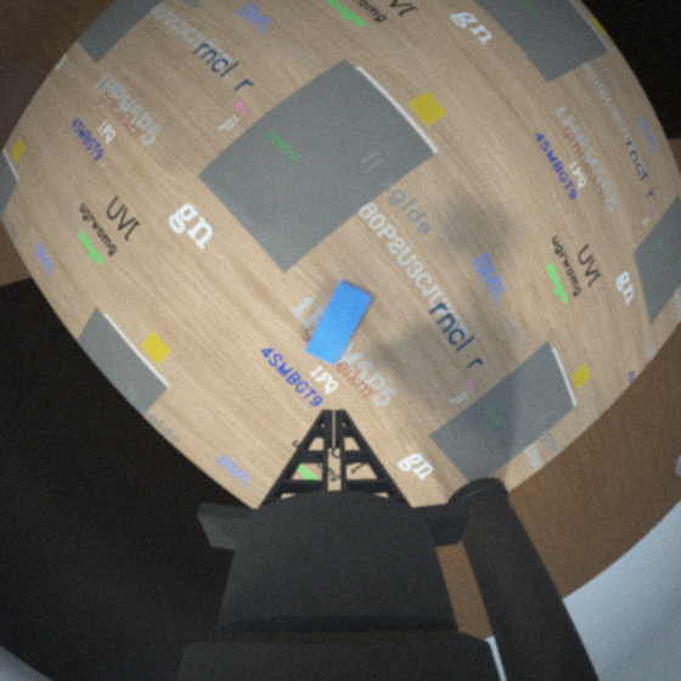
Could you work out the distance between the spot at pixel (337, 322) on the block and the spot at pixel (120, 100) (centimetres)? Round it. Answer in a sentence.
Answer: The Euclidean distance from the spot at pixel (337, 322) on the block to the spot at pixel (120, 100) measures 33 cm.
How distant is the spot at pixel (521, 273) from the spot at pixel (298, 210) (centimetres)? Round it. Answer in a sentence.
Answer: In the real scene, the spot at pixel (298, 210) and the spot at pixel (521, 273) are separated by 22 cm, point to point.
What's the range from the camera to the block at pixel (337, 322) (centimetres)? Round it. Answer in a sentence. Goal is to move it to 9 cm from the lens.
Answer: Measured from the camera, the block at pixel (337, 322) is 26 cm away.
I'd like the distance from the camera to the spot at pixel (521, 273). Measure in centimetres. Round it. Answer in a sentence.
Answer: The camera sees the spot at pixel (521, 273) at a depth of 27 cm.
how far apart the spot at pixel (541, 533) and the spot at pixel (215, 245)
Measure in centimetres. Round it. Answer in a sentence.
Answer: From the spot at pixel (541, 533) to the spot at pixel (215, 245) it is 230 cm.
